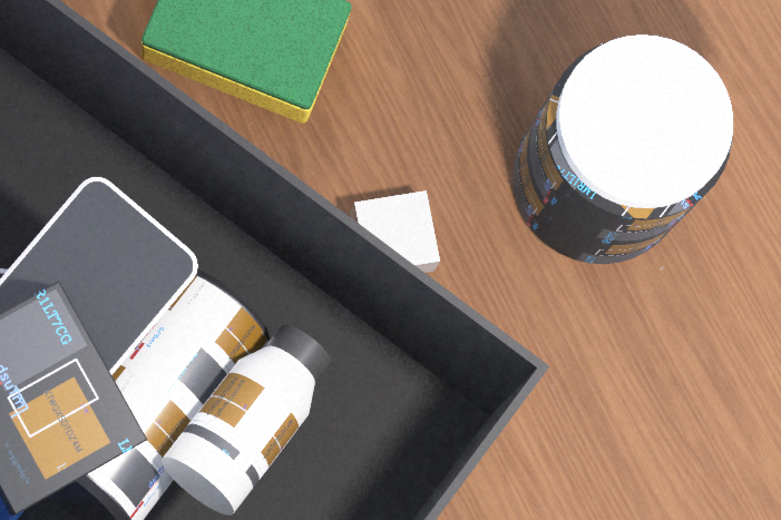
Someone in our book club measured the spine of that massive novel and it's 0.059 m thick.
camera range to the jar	1.34 m
